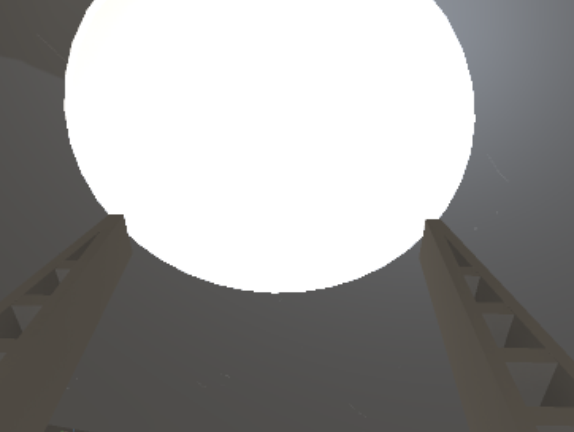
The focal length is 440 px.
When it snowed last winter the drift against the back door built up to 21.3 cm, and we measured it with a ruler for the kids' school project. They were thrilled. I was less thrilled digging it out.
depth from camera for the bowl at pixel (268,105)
22.1 cm

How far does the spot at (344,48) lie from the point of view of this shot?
20.1 cm

